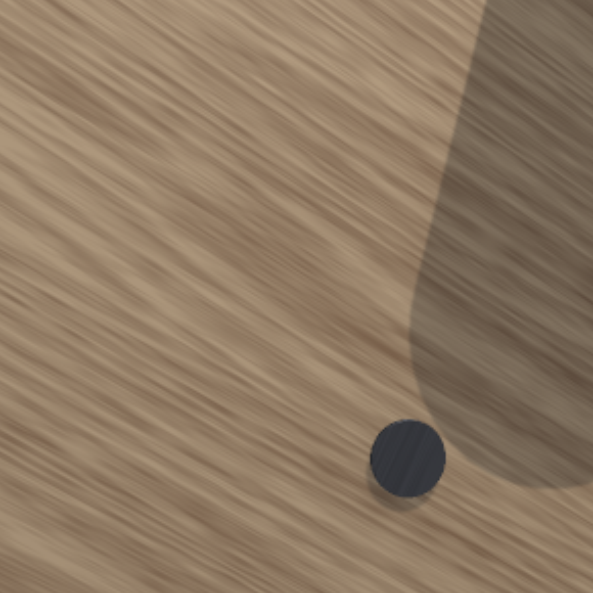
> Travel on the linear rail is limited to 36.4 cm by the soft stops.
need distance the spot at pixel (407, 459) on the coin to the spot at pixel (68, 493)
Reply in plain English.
Straight-line distance, the spot at pixel (407, 459) on the coin to the spot at pixel (68, 493): 8.7 cm.
